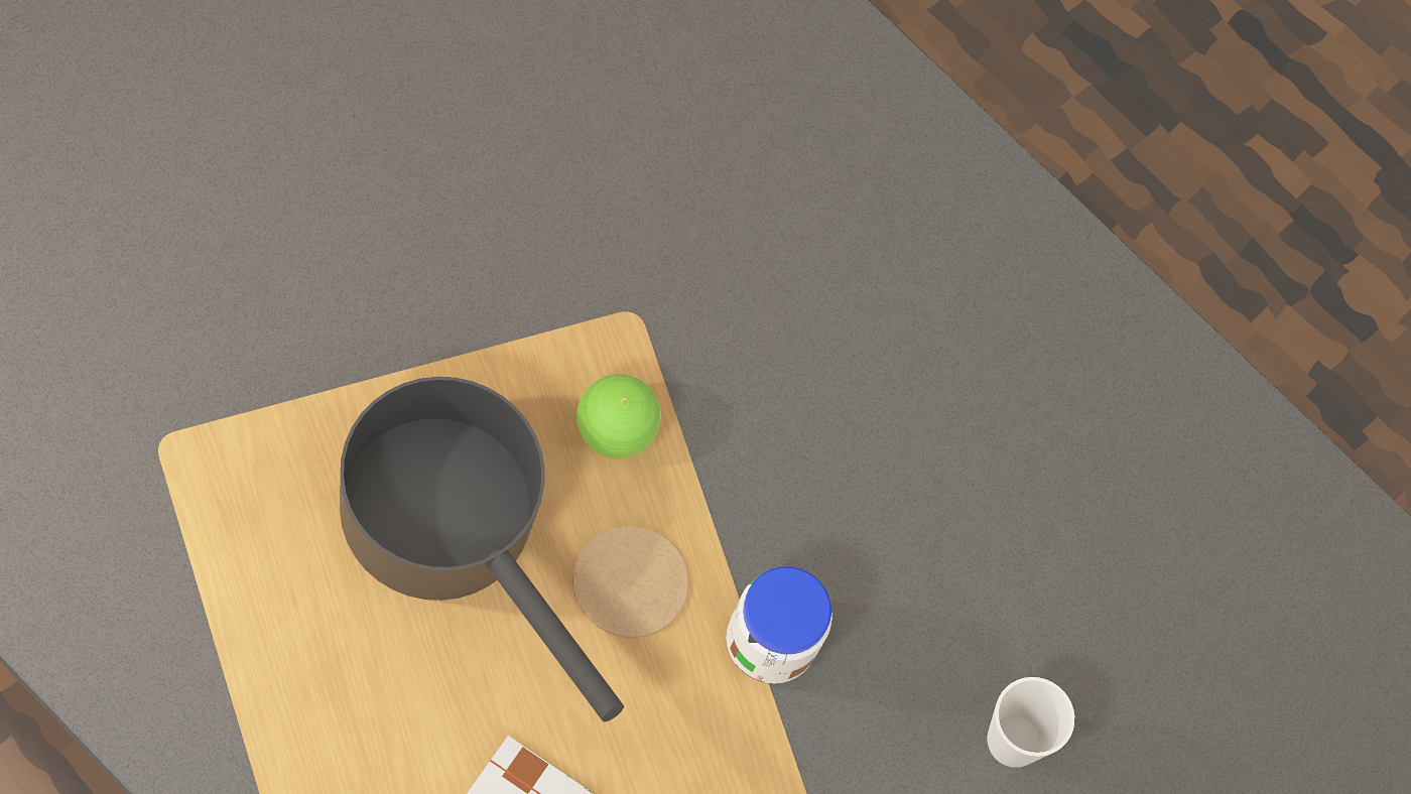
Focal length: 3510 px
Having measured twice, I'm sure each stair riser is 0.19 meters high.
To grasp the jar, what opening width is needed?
0.08 meters
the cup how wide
0.08 meters
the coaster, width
0.1 meters
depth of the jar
2.9 meters
